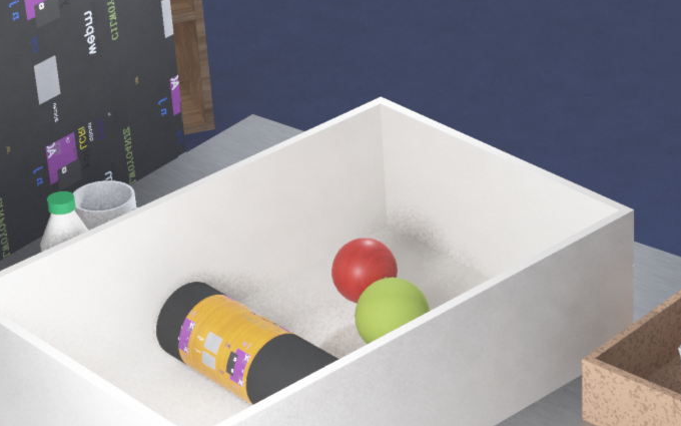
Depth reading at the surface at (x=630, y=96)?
4.48m.

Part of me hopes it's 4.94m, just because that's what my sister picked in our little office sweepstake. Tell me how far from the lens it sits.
4.48m.

